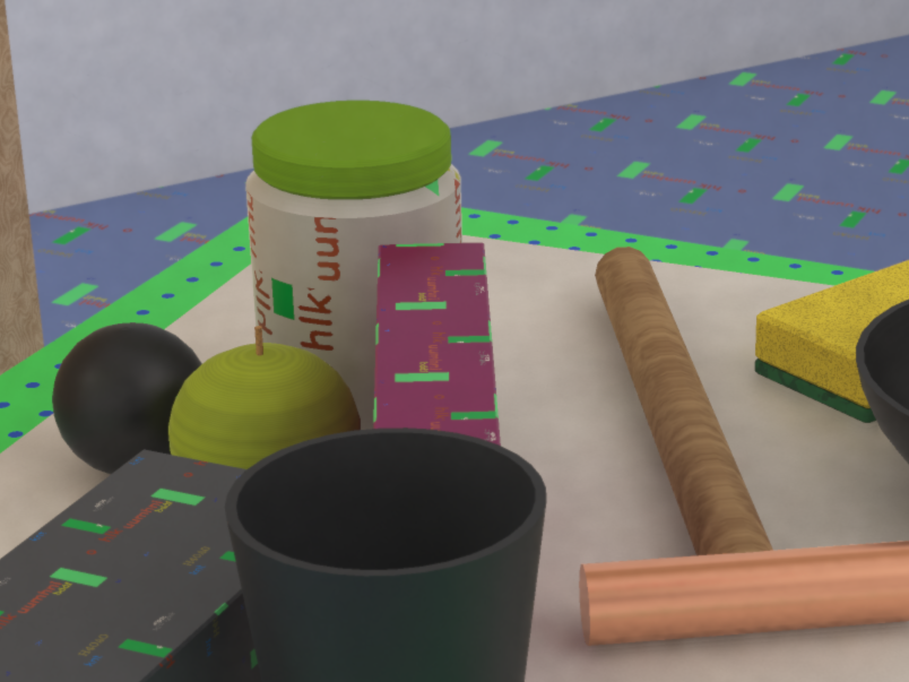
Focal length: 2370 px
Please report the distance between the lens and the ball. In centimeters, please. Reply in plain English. Roughly 84 centimeters.
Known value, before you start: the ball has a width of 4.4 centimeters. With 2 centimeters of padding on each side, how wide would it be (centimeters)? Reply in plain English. That comes to 8.4 centimeters.
